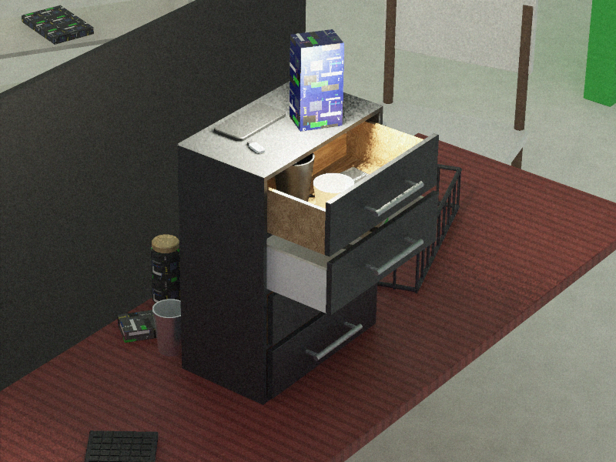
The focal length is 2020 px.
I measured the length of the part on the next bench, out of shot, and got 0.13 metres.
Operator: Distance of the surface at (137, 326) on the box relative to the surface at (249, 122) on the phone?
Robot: around 0.54 metres
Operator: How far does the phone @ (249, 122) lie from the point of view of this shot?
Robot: around 3.86 metres
